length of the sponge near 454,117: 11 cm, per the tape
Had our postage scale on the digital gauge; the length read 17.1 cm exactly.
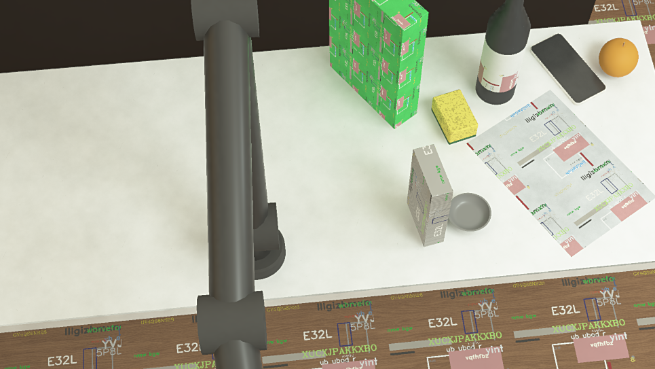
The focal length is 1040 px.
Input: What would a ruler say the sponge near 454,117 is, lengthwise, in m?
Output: 0.11m
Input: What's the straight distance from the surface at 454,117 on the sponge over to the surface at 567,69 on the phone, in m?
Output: 0.31m
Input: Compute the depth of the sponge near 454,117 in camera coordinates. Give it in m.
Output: 2.19m
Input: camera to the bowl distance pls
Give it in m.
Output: 2.14m
